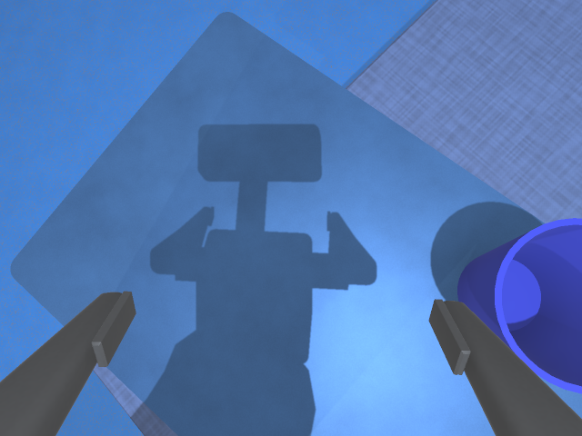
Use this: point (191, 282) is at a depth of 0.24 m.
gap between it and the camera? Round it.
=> 0.24 m
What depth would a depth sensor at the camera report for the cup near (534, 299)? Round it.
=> 0.22 m
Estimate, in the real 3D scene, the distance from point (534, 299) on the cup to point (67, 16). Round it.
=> 1.22 m
